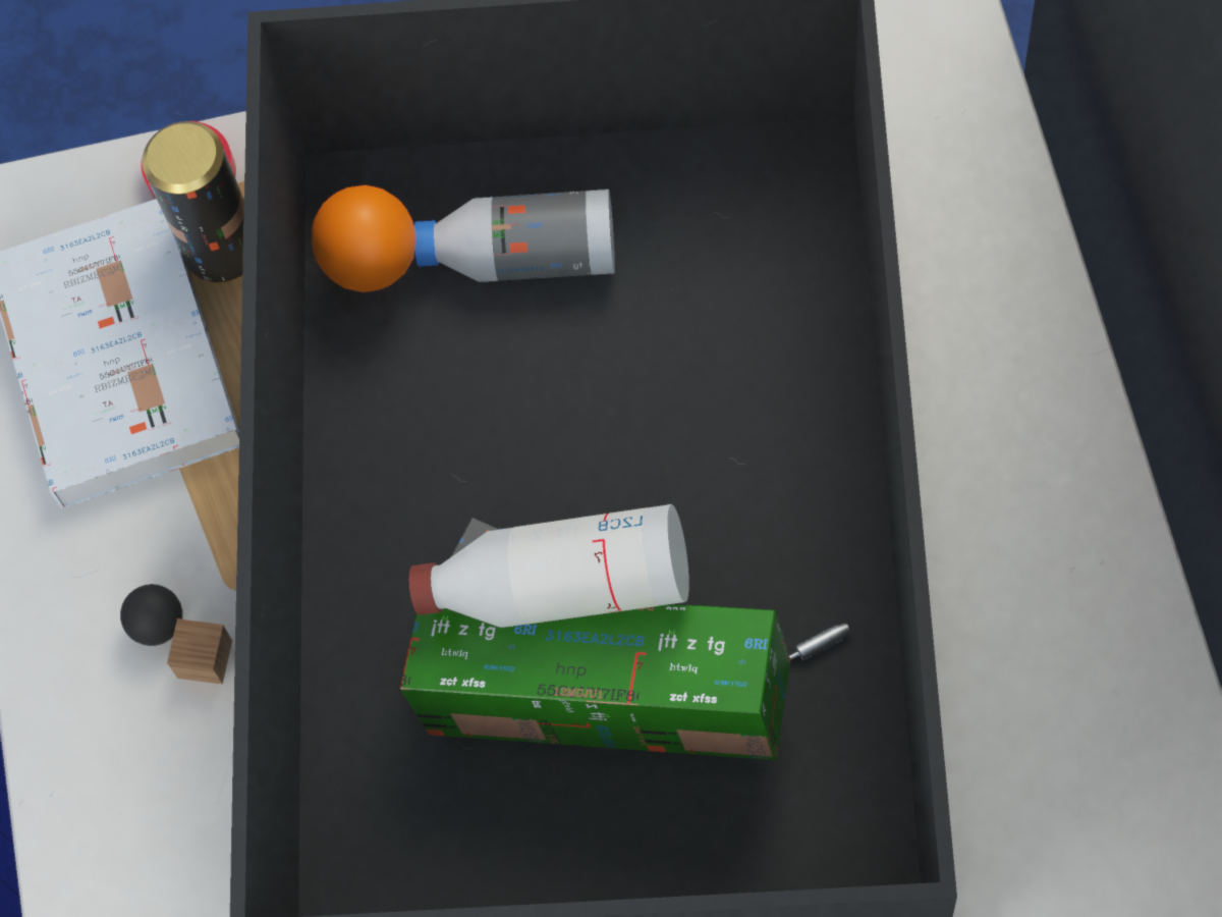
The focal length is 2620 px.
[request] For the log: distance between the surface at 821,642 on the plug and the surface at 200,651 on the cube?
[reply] ~0.39 metres.
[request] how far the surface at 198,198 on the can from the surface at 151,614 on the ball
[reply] ~0.27 metres.
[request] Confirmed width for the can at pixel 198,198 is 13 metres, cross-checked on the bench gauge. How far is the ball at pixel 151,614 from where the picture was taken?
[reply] ~1.66 metres.
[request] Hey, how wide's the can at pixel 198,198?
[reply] 13 metres can't be right. It looks like about 0.05 metres.
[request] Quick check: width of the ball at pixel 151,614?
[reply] ~0.04 metres.
